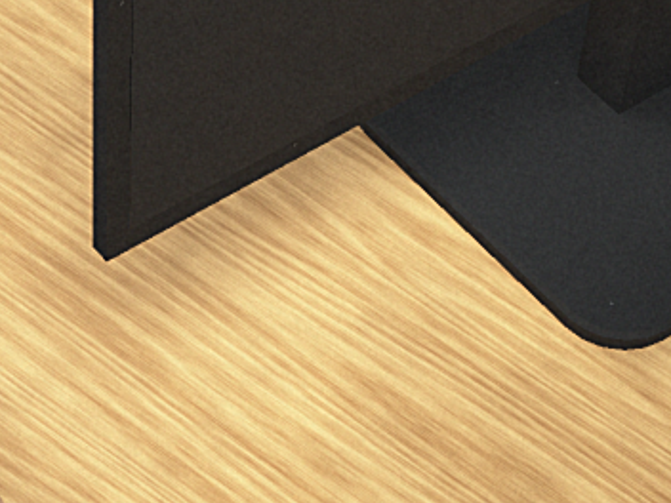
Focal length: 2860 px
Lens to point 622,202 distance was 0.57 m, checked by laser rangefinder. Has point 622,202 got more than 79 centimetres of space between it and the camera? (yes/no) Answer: no
